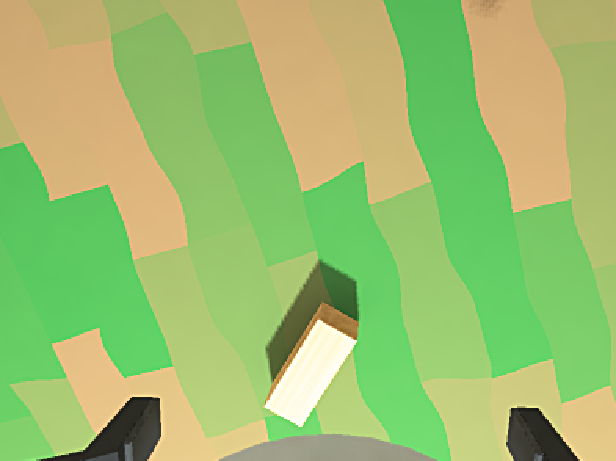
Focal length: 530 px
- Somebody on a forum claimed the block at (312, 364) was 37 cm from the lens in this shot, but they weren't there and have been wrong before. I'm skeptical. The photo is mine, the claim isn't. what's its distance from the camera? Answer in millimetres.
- 266 mm
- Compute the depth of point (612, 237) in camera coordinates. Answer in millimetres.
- 255 mm
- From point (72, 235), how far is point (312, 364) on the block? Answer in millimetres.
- 145 mm
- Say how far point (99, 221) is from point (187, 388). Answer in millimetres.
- 105 mm
